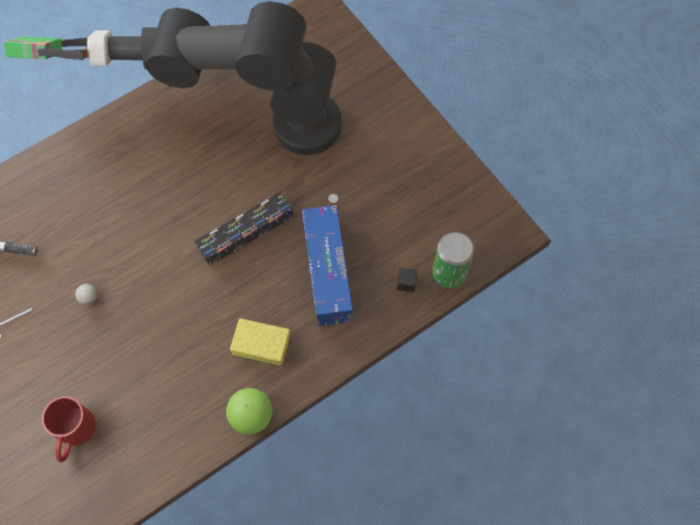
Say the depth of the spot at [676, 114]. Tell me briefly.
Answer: Relative to the camera, the spot at [676, 114] sits at a depth of 8.7 feet.
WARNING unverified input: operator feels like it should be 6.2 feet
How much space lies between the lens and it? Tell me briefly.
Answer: The depth of the spot at [676, 114] is 8.7 feet.
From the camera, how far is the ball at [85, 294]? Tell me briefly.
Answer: The distance from the camera to the ball at [85, 294] is 5.3 feet.
